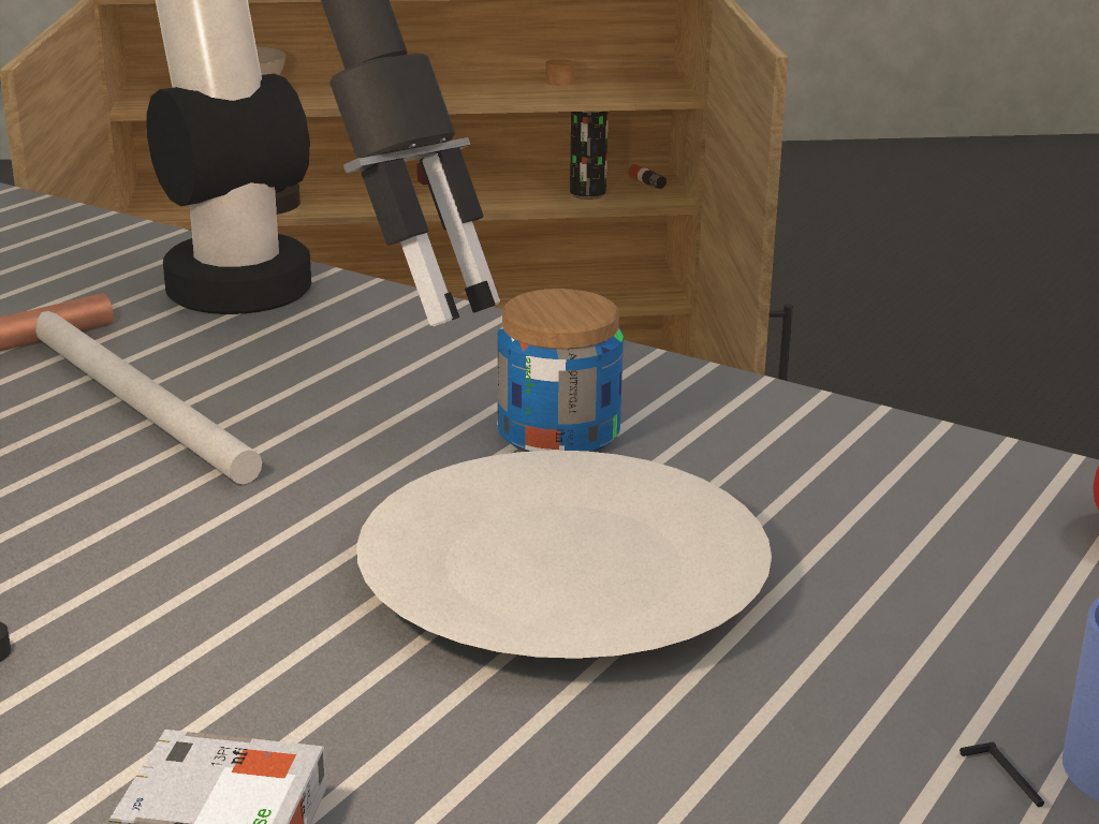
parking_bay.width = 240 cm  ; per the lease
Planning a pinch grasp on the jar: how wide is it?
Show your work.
Distance from the camera ≈ 112.0 cm
Endpoints: (498, 370), (621, 370)
Span in the image = 621 − 498 = 123 px
Focal length ≈ 1600 px
Physical span = distance from the camera × span in the image / focal length = 112.0 × 123 / 1600 = 8.6 cm
